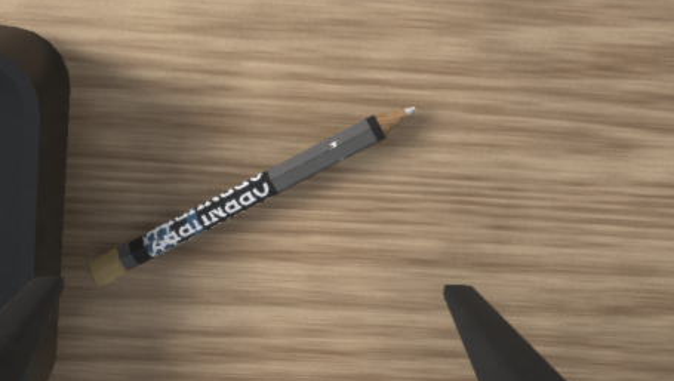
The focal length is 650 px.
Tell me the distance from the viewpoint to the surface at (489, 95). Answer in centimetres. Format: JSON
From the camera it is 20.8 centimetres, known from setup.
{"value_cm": 20.8}

